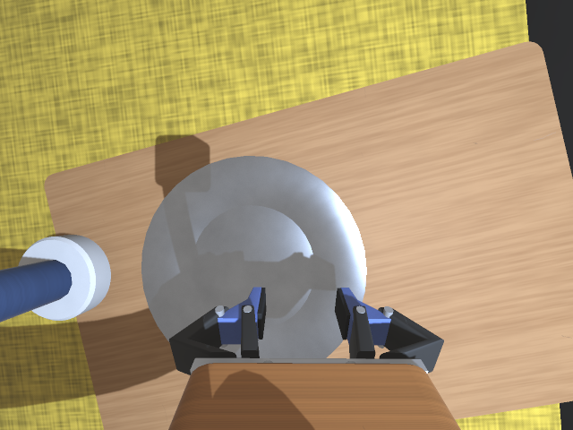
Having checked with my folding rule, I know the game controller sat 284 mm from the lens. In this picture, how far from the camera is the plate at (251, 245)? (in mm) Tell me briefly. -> The plate at (251, 245) has a depth from the camera of 214 mm.
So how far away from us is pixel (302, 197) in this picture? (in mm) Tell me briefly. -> Seen from the camera, pixel (302, 197) lies at a depth of 202 mm.
